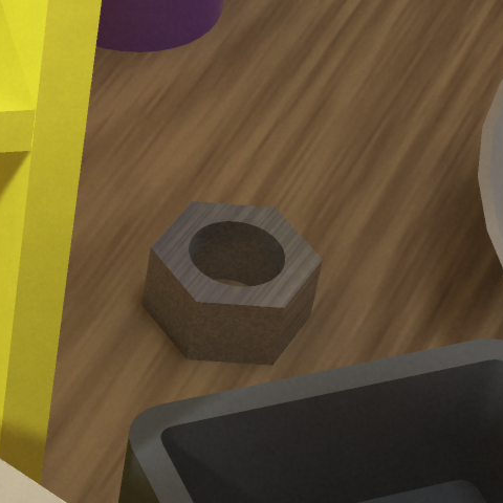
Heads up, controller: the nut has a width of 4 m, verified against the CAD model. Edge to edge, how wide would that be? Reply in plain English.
It looks closer to 4 cm, so I'd double-check that 4 m.
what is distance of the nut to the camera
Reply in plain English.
Depth: 63 cm.
